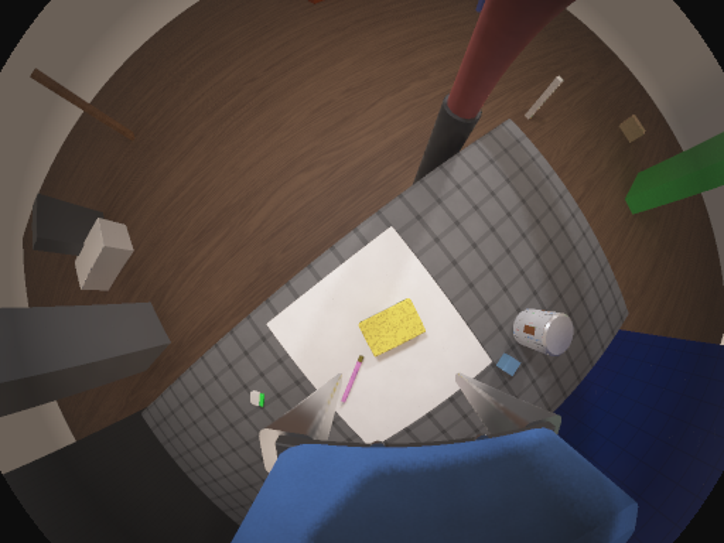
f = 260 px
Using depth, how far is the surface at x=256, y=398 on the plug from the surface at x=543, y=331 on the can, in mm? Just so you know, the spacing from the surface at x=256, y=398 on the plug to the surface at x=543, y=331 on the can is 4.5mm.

About 539mm, going by the photo. Is 4.5mm a typo?

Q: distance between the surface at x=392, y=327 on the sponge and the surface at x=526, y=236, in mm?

328mm

